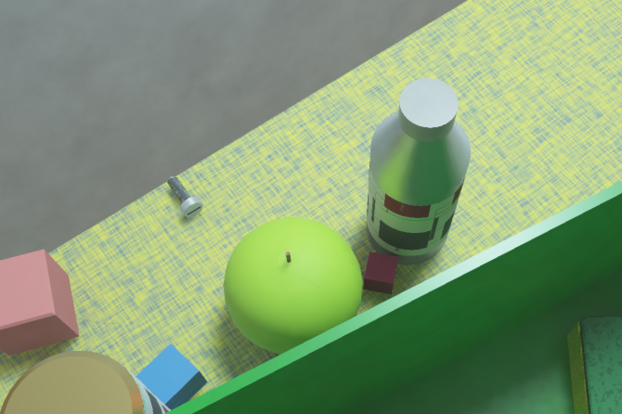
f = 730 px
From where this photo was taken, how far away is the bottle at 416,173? approx. 393 millimeters
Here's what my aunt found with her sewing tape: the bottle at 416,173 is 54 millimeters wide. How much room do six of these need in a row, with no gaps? 324 millimeters
